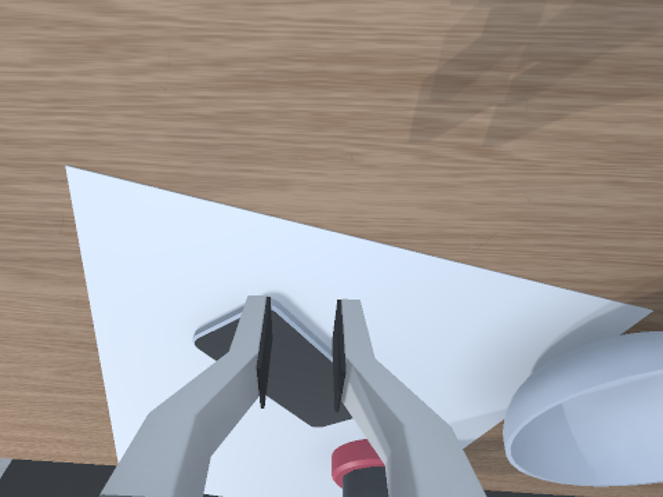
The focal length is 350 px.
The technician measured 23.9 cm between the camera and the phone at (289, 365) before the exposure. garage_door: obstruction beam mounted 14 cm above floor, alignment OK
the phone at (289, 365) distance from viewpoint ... 23.9 cm.
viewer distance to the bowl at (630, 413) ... 27.5 cm.
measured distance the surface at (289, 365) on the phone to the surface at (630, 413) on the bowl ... 24.9 cm.
